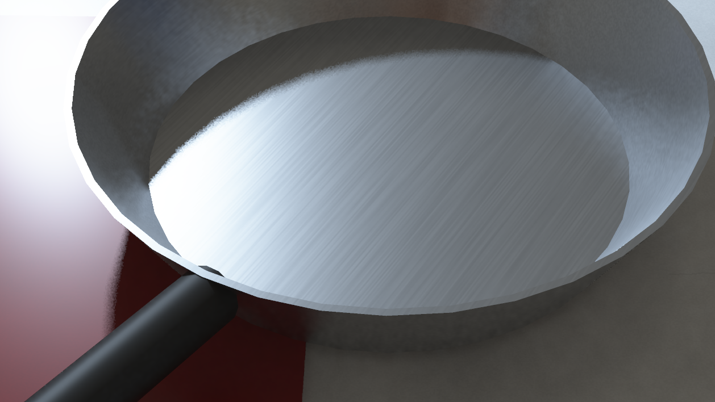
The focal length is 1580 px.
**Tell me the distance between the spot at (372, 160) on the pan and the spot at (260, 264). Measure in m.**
About 0.07m.

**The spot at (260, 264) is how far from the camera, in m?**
About 0.571m.

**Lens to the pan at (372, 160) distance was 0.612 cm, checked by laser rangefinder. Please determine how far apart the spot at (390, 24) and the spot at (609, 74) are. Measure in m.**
About 0.099m.

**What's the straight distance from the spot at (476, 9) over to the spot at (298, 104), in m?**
About 0.093m.

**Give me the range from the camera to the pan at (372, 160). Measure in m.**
Roughly 0.612m. The 0.612 cm figure must have the wrong number or unit.

